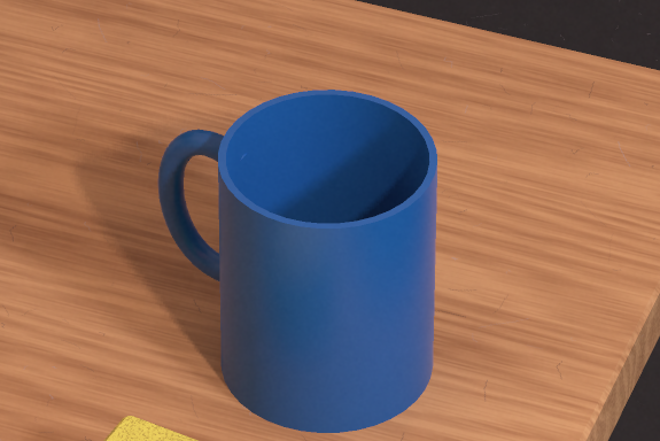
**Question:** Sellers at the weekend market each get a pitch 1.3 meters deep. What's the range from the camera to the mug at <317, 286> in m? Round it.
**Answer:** Depth: 1.8 meters.

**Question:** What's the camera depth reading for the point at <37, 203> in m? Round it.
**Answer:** Around 2 meters.

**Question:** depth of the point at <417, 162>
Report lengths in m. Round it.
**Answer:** Around 1.8 meters.

